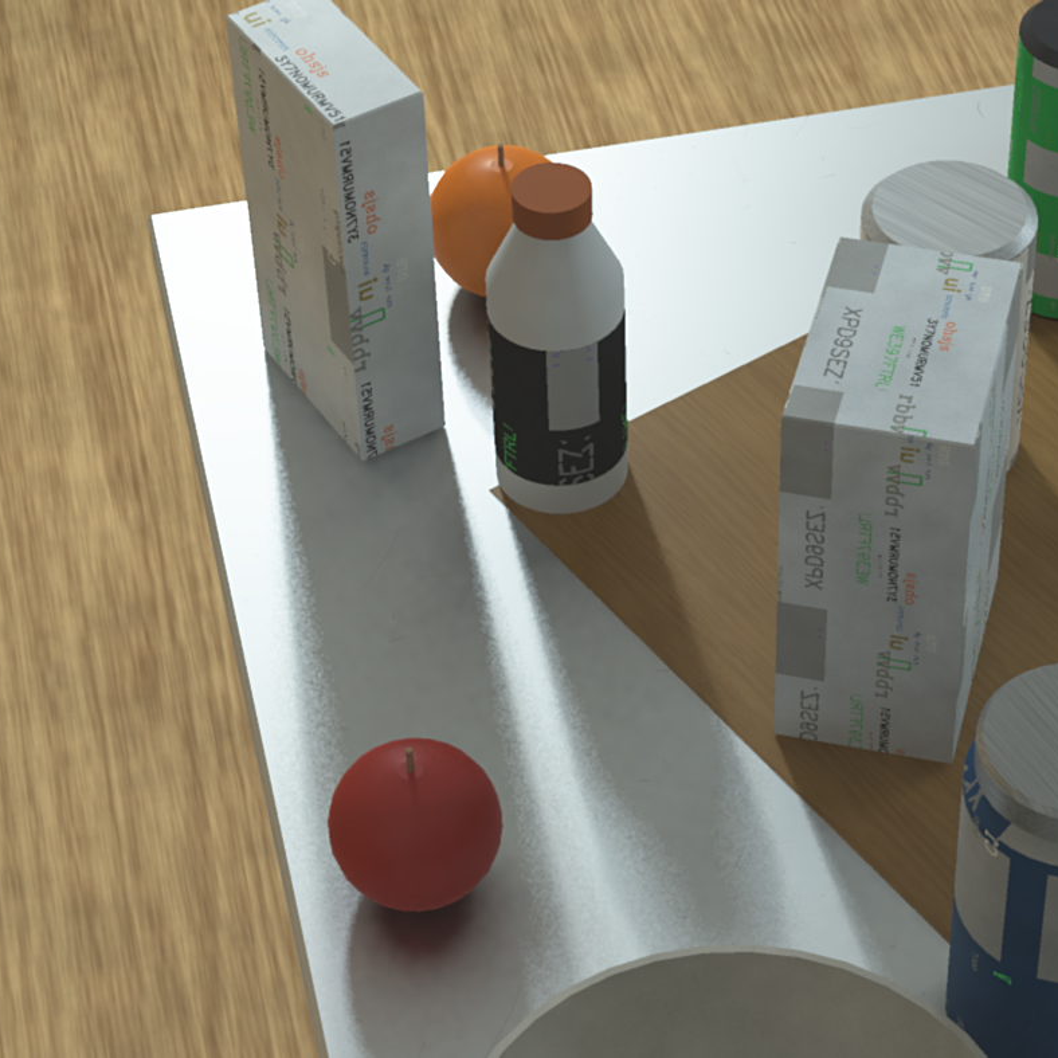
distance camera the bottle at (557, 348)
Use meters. 1.301 meters
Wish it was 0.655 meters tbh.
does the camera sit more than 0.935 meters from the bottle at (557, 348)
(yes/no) yes
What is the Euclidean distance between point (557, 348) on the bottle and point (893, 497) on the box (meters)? 0.178 meters
